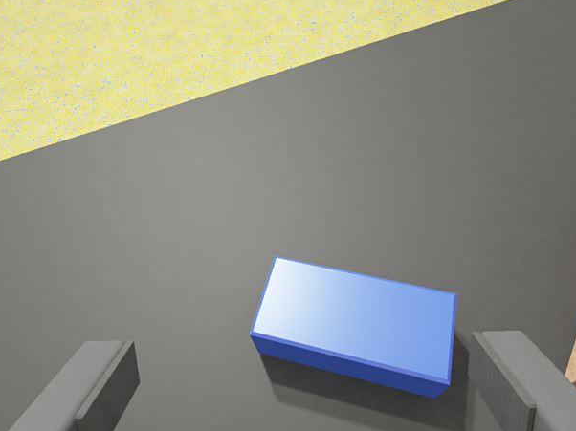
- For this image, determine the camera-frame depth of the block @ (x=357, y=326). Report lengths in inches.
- About 6.8 inches.
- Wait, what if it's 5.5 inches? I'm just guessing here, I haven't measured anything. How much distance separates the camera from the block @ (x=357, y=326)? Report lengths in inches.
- About 6.8 inches.
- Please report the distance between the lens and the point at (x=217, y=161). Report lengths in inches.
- About 10.5 inches.
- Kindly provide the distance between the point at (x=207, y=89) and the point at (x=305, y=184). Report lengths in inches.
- About 52 inches.
